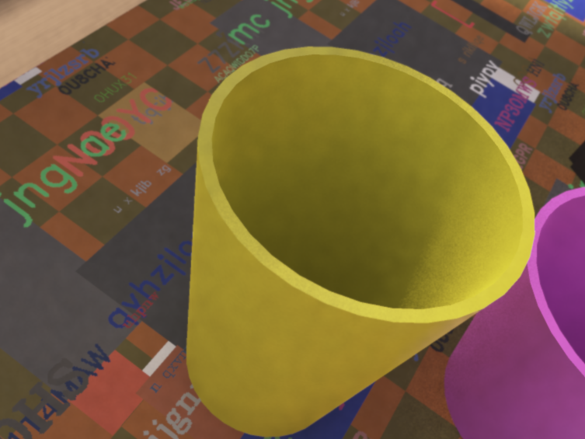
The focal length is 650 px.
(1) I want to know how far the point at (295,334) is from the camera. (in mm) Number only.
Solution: 140
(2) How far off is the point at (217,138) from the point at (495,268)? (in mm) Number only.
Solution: 72
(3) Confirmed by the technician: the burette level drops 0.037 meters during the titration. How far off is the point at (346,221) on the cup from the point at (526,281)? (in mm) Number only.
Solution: 58
